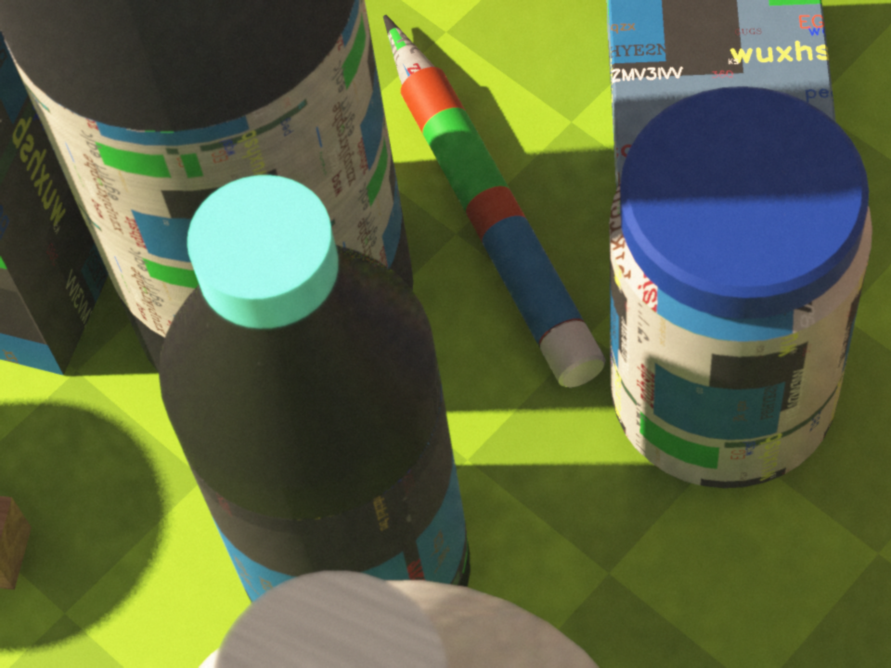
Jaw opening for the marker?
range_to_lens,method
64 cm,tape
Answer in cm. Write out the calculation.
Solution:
Depth = 64.0 cm (as stated)
Opposite edges: (465, 210), (507, 186)
Size in pixels = √((507 − 465)² + (210 − 186)²) = 48 px
Focal length ≈ 2060 px
Physical size = depth × size in pixels / focal length = 64.0 × 48 / 2060 = 1.5 cm
